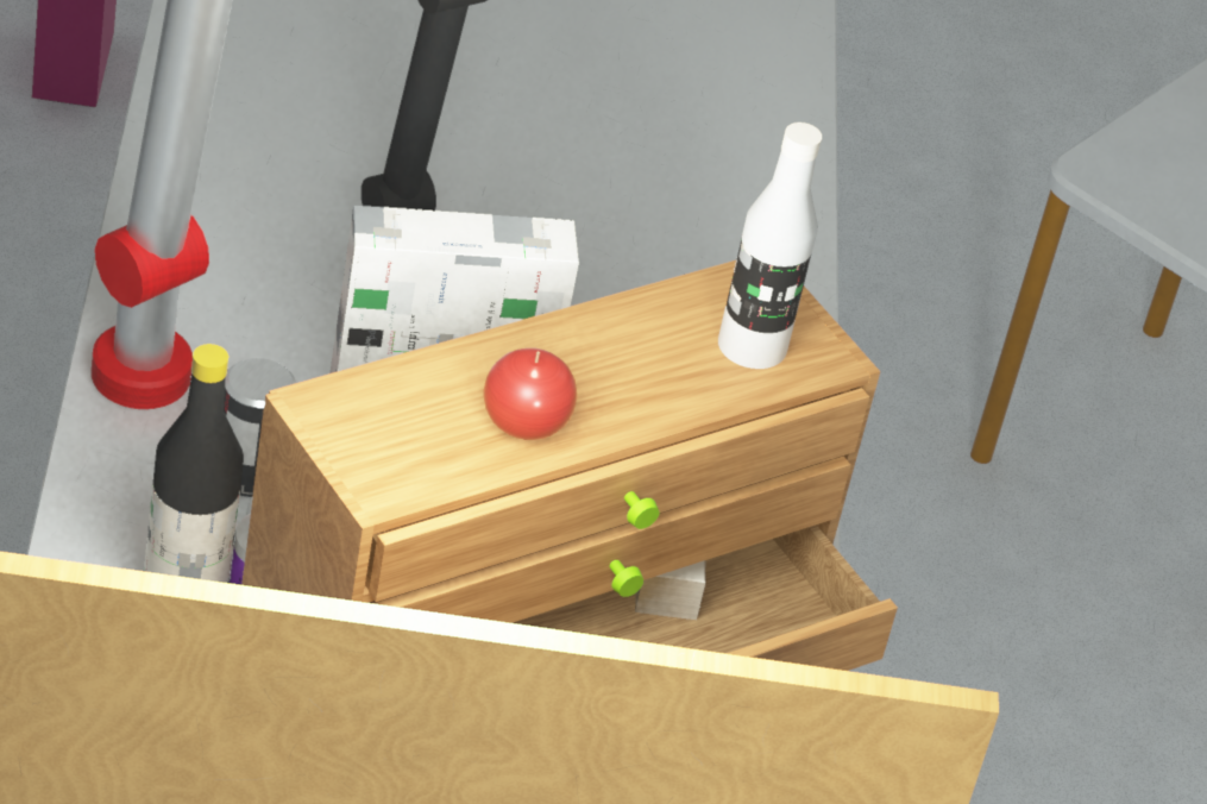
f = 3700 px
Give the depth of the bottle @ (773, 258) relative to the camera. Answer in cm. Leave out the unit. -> 307
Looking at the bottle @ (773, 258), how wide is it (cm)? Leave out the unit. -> 6
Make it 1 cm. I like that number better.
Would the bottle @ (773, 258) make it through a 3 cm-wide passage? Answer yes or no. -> No.
